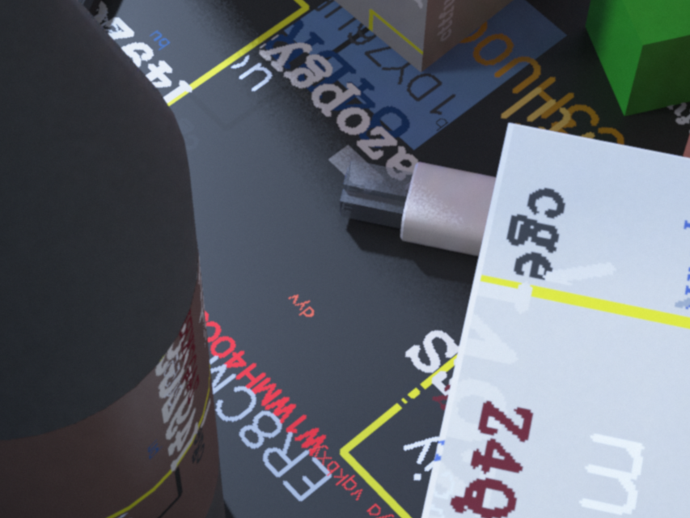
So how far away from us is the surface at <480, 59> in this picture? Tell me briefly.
In camera coordinates, the surface at <480, 59> has a depth of 447 mm.

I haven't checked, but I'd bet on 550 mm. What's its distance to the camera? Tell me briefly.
The camera sees the surface at <480, 59> at a depth of 447 mm.

